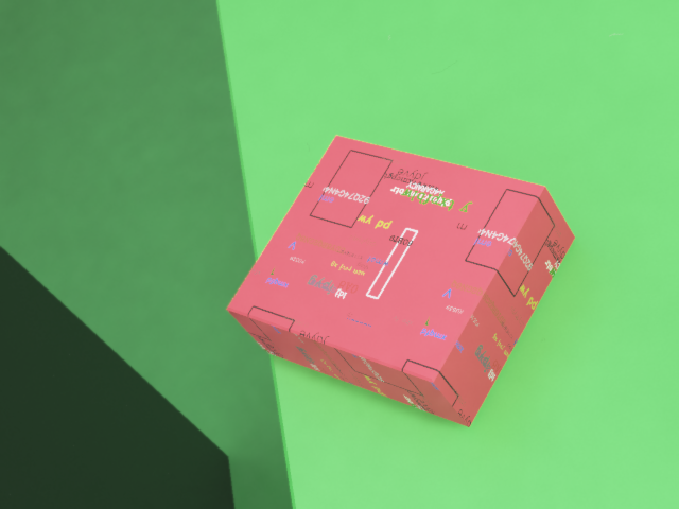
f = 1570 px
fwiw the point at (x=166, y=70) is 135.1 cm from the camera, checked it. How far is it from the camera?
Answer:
From what you told me, 135.1 cm.
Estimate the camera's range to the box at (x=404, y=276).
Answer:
Depth: 38.5 cm.
